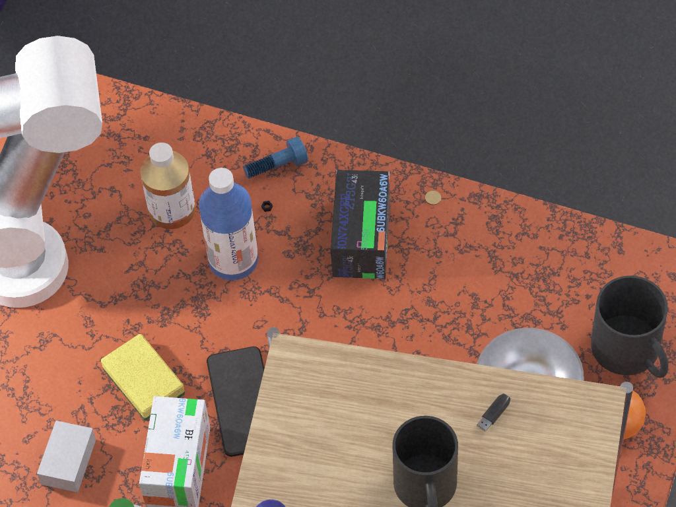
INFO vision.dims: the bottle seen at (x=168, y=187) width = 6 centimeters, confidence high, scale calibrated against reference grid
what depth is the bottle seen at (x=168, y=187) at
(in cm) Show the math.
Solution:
Actual span = 6.0 cm (given)
Edge pixels: (144, 190), (190, 180)
Apparent span = sqrt((190 - 144)**2 + (190 - 180)**2) = 47 px
Focal length ~ 2020 px
Depth = focal length * actual span / apparent span = 2020 * 6.0 / 47 = 257.9 cm
